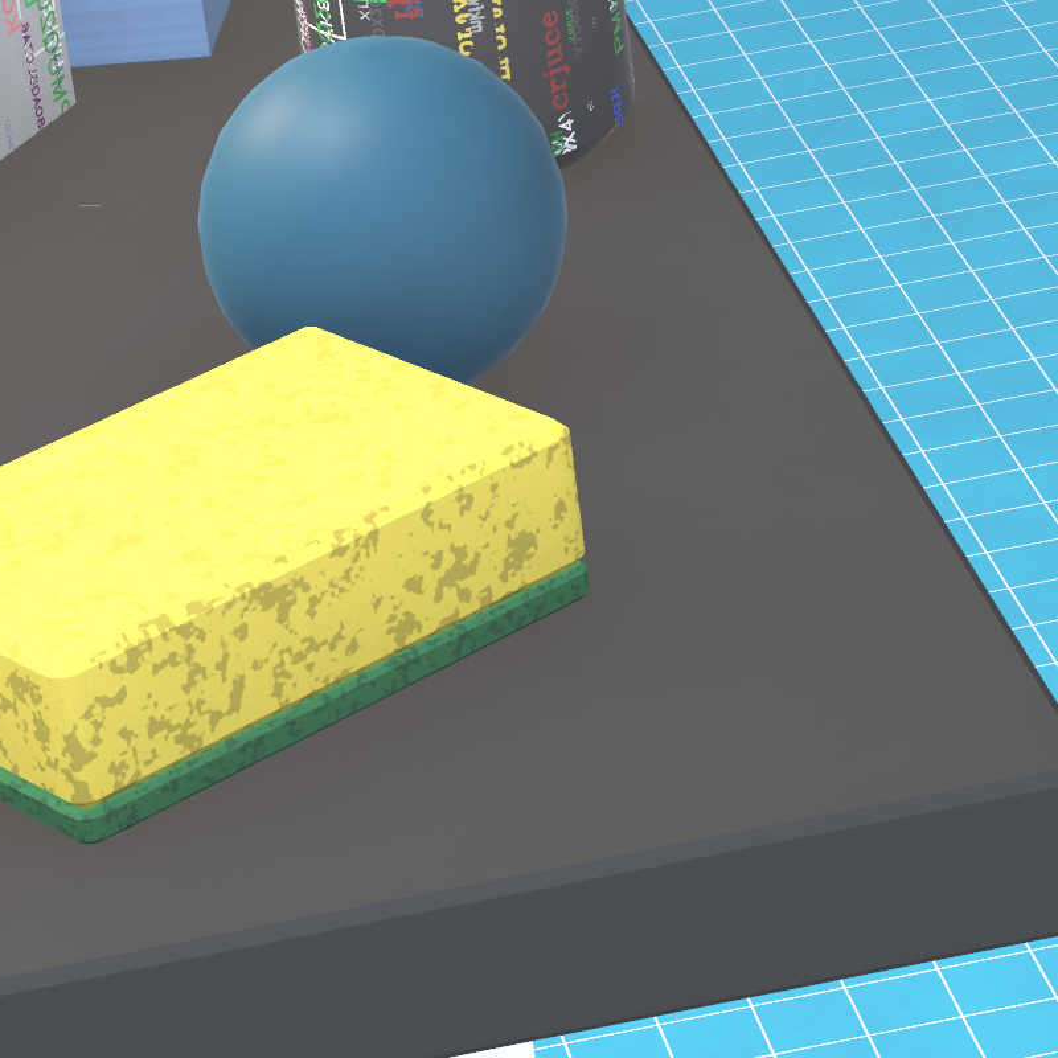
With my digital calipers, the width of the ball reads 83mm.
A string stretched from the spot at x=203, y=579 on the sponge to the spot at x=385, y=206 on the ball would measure 142mm.
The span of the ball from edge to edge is 83mm.
